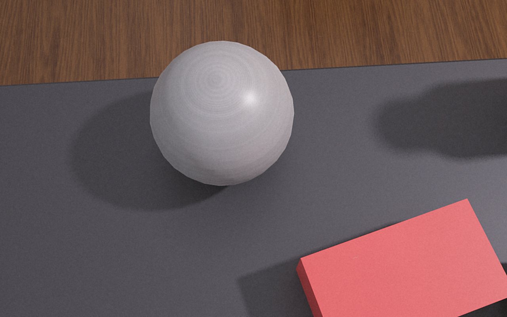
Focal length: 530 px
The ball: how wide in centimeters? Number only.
6.3

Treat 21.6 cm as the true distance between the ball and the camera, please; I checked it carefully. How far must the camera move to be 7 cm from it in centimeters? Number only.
14.6

